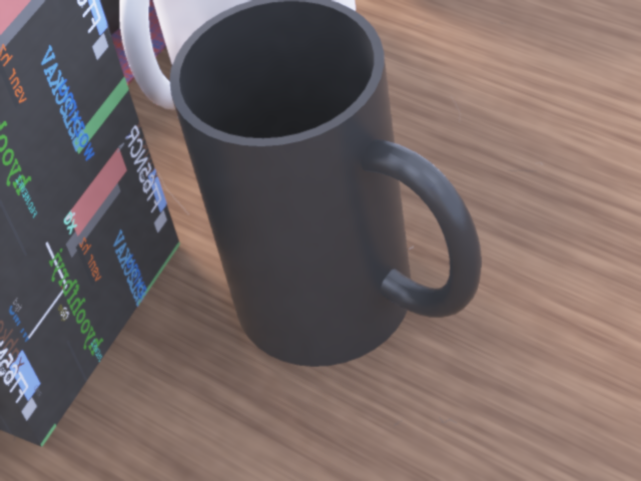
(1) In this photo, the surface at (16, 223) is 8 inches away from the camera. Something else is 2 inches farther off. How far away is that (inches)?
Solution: That would be 10 inches.
